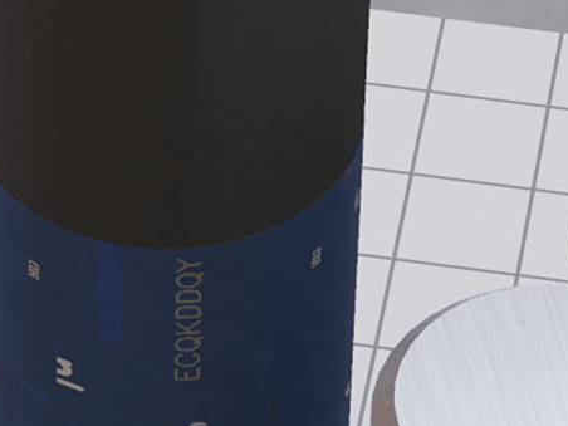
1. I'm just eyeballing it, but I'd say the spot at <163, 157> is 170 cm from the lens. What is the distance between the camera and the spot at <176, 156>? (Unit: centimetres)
Roughly 115.6 cm from the viewpoint.
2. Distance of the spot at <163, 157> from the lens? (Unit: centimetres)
Estimated at 115.6 cm.
